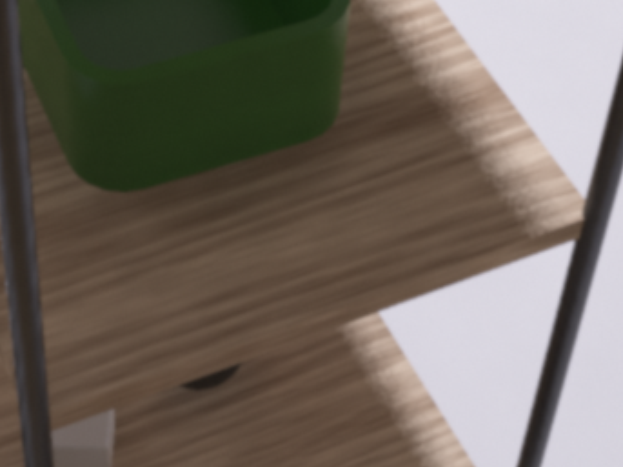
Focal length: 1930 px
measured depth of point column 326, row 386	1002 mm.
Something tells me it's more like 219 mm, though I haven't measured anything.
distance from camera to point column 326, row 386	1002 mm.
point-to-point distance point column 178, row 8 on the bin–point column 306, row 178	106 mm.
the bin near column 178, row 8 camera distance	823 mm.
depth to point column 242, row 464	970 mm.
